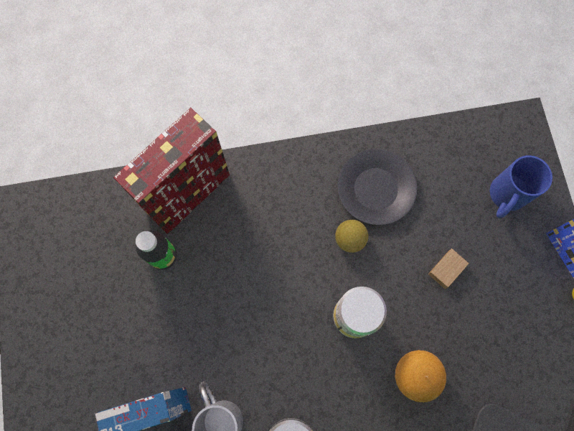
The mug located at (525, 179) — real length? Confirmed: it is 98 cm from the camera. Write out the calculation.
Distance from the camera = 98.0 cm, as given
Edges: (493, 200), (547, 165)
Apparent size = sqrt((547 - 493)^2 + (200 - 165)^2) = 64 px
Focal length: about 570 px
Actual size = distance from the camera * apparent size / focal length = 98.0 * 64 / 570 = 11.0 cm
